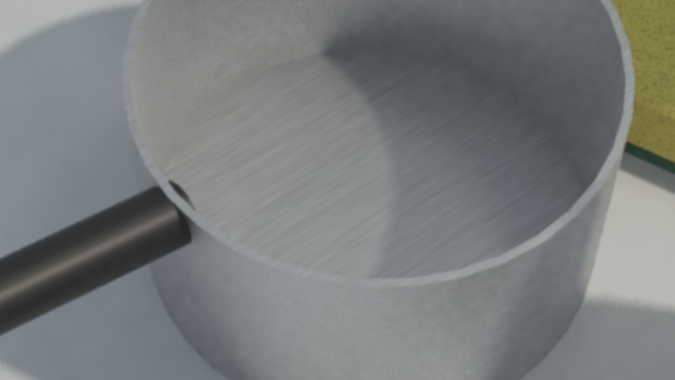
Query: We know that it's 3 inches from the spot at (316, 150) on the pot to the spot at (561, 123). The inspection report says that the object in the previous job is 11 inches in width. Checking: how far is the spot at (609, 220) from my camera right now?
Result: ~27 inches.
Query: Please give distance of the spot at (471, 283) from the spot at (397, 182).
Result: ~4 inches.
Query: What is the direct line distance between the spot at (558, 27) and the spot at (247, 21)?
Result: ~4 inches.
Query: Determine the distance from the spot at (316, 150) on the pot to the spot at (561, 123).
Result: 3 inches.
